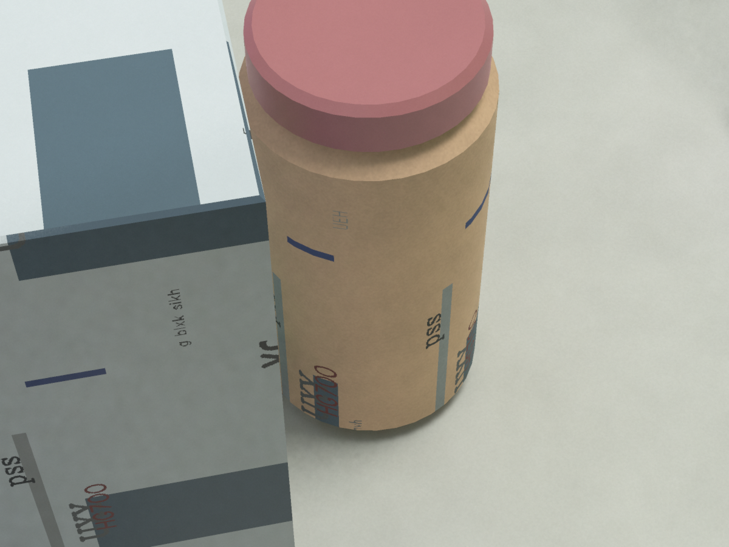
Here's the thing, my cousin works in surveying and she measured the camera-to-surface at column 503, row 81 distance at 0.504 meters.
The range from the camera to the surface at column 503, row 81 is 0.504 meters.
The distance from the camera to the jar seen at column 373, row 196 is 0.338 meters.
